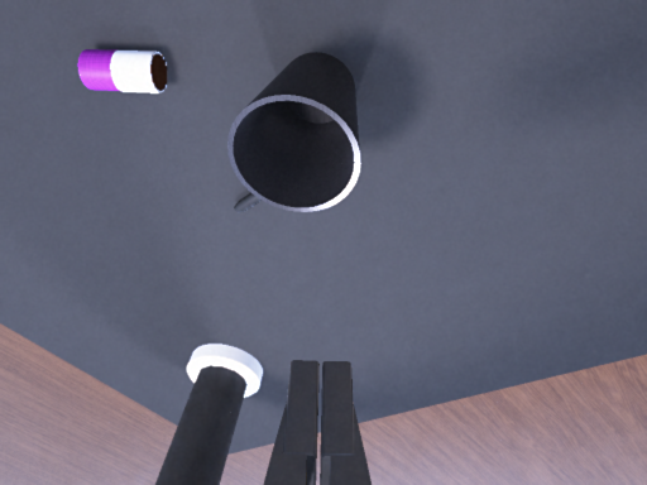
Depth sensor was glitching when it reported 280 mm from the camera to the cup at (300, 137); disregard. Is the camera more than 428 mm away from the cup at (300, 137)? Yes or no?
No.
